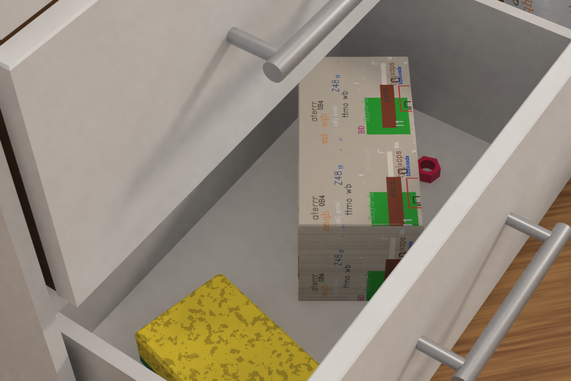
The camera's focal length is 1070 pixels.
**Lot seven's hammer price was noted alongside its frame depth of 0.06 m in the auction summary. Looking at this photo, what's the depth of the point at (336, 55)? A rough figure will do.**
0.78 m

